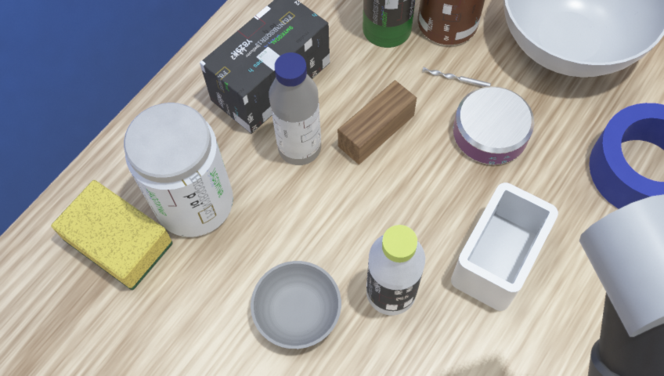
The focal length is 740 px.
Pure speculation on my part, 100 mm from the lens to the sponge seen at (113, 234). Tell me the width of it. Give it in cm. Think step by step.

Depth ≈ 75.4 cm
Edge pixels: (91, 261), (132, 206)
Apparent size = √((132 - 91)² + (261 - 206)²) = 69 px
Actual size = depth × apparent size / focal length = 75.4 × 69 / 740 = 7.0 cm
